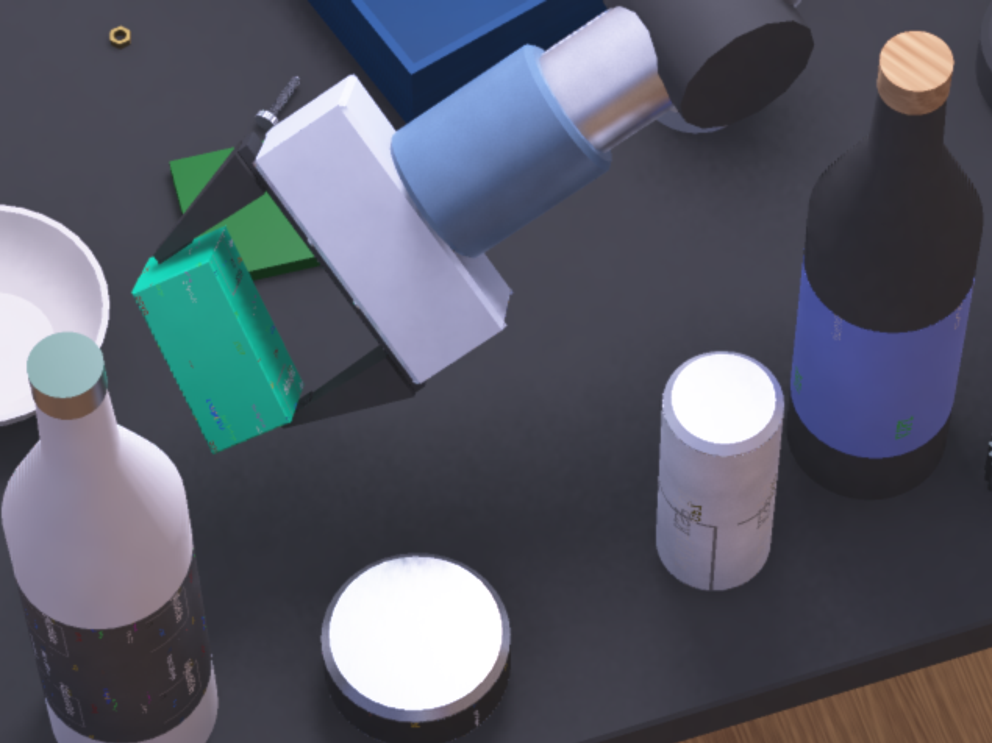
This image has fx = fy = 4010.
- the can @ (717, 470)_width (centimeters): 5
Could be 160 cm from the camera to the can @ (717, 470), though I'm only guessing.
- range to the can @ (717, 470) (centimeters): 175
